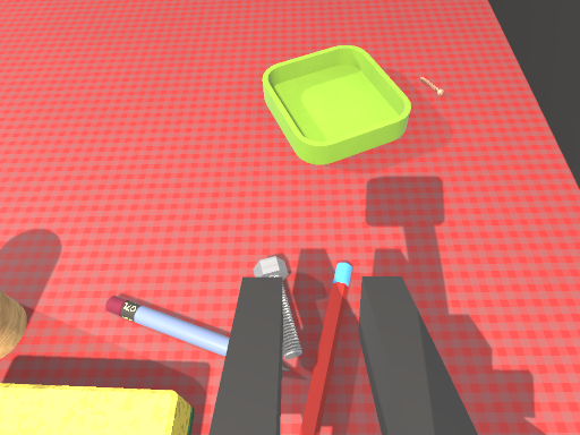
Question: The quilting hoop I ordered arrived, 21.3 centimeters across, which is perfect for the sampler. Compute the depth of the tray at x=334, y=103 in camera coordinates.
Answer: 31.6 centimeters

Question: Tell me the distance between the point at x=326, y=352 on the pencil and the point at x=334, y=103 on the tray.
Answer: 18.6 centimeters

